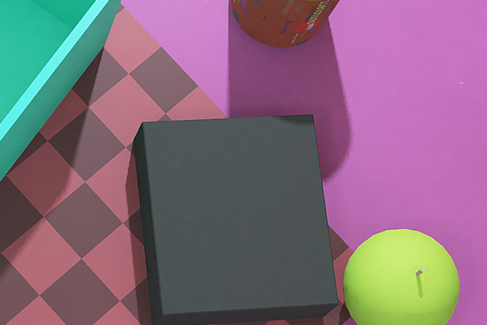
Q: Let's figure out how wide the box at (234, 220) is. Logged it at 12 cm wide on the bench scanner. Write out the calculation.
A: Physical span = 12.0 cm (given)
Answer: 12.0 cm
